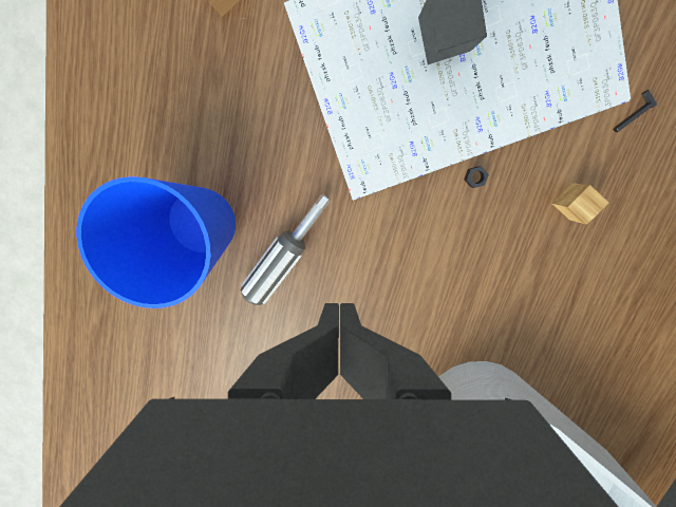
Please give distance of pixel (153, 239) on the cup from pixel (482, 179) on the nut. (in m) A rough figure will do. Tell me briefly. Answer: Estimated: 0.28 m.
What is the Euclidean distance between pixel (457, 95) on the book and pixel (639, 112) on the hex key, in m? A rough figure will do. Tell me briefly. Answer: Just about 0.16 m.
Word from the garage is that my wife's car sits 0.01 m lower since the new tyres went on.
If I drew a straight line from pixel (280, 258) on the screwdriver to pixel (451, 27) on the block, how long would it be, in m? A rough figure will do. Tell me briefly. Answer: The distance is about 0.2 m.
